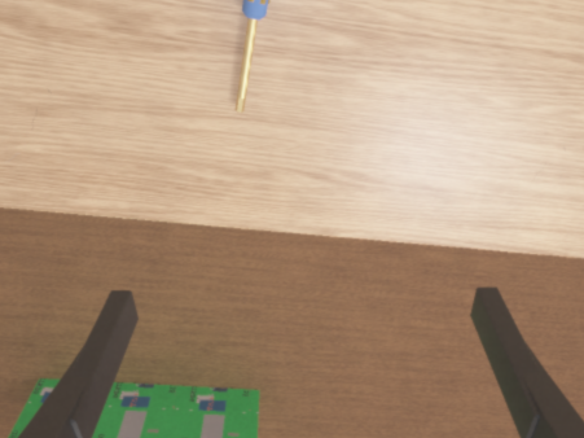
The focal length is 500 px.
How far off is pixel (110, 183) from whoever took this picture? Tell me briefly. Roughly 38 centimeters.
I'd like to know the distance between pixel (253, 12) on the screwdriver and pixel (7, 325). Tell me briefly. 154.1 centimeters or so.
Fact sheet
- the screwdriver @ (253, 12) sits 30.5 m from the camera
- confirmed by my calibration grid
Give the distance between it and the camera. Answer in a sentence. About 30.5 centimeters, going by the photo. Is 30.5 m a typo?
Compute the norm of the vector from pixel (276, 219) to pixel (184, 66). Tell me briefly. Around 13.5 centimeters, point to point.
